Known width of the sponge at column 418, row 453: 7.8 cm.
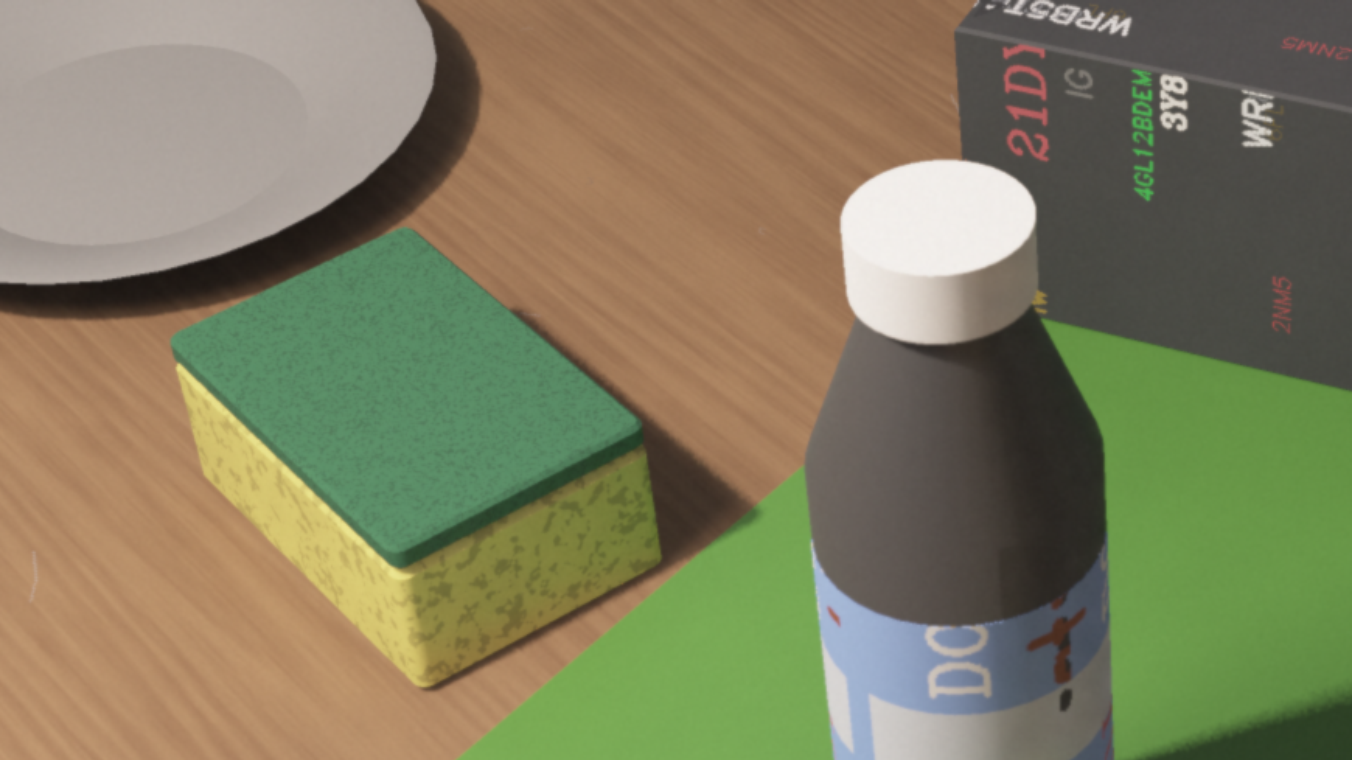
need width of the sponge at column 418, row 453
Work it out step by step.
True size = 7.8 cm (your figure)
So the width is 7.8 cm.
